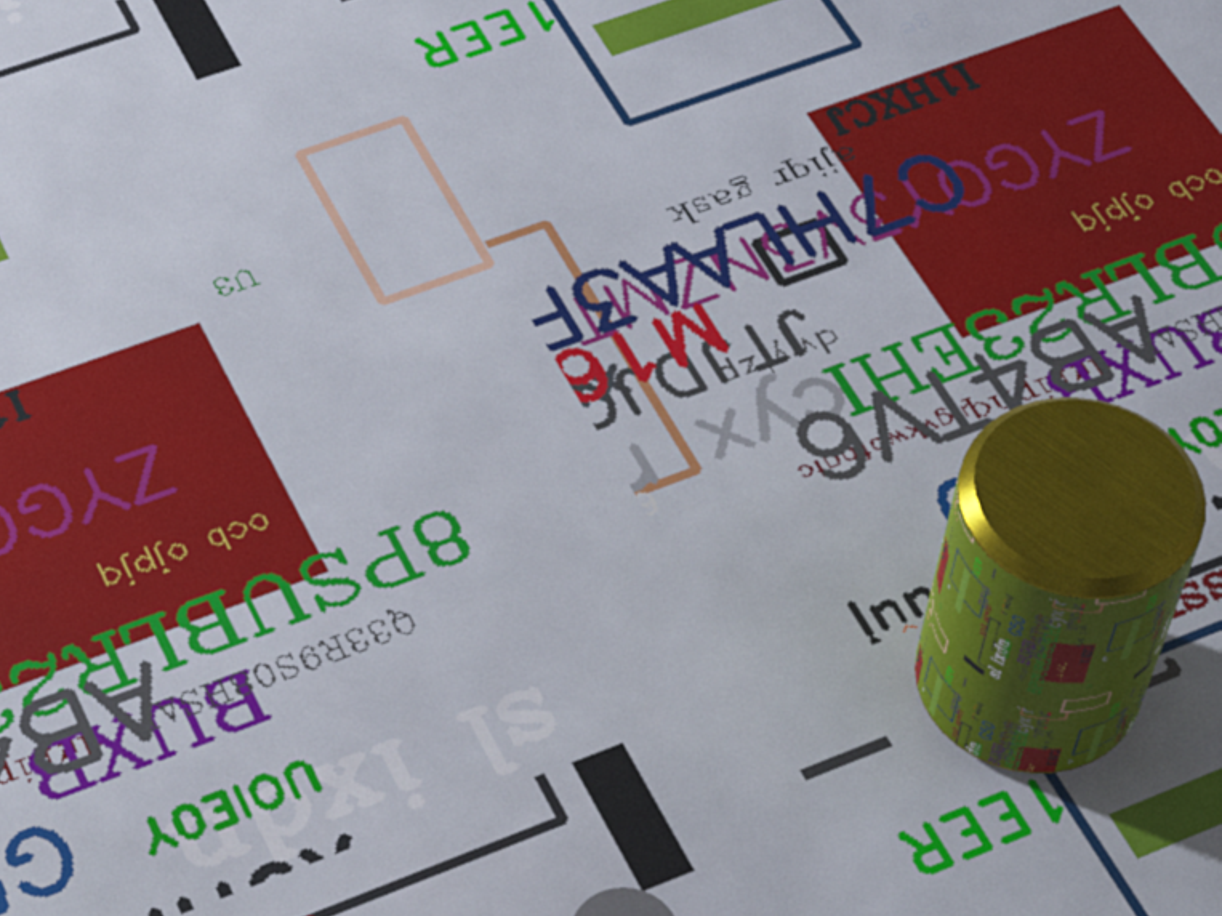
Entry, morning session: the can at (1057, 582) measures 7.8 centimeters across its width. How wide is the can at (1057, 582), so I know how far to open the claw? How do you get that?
True size = 7.8 cm (from the question)
No estimate is needed, so the answer is 7.8 cm.
